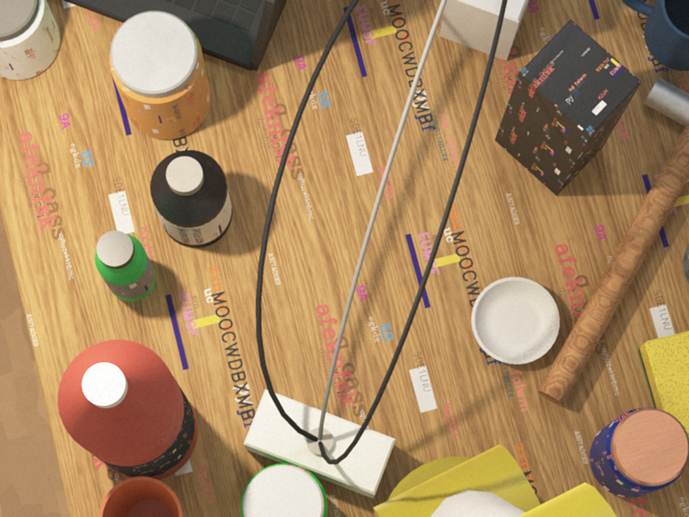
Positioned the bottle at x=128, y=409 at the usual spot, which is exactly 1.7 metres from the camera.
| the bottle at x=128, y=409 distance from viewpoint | 1.7 metres. |
